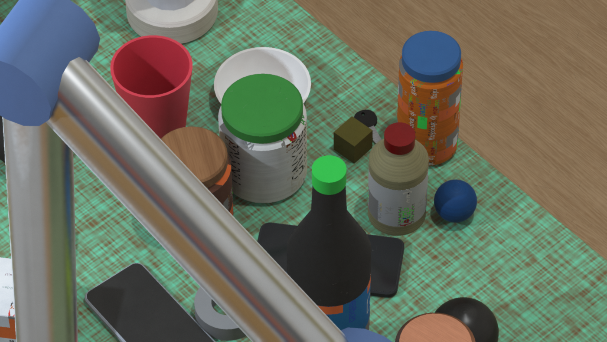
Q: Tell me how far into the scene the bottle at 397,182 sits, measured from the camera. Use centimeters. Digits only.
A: 241
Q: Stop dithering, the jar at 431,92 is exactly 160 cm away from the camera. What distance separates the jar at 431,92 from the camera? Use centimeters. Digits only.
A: 160
